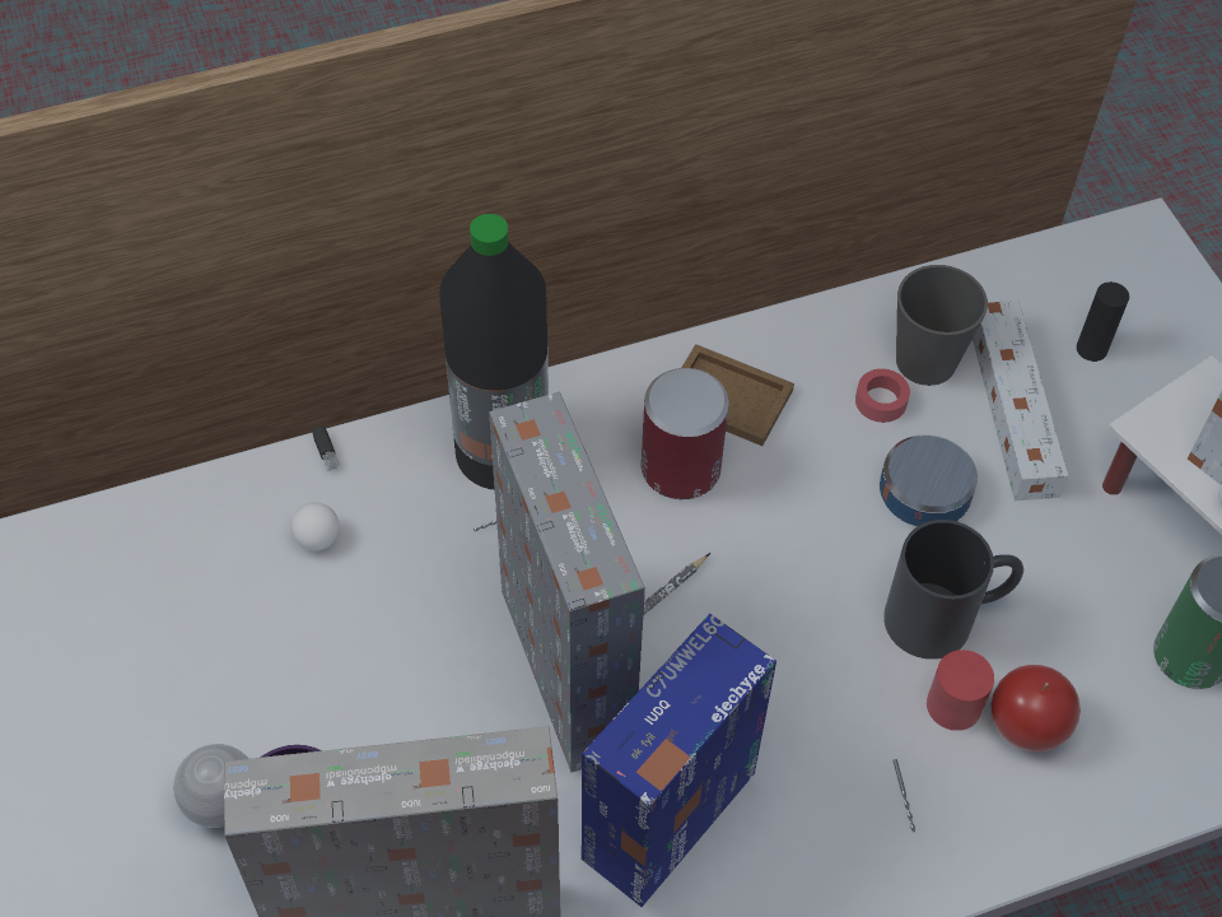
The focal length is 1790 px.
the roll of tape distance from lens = 1709 millimeters.
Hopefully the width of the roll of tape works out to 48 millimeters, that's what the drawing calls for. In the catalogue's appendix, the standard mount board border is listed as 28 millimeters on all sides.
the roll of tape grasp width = 47 millimeters.
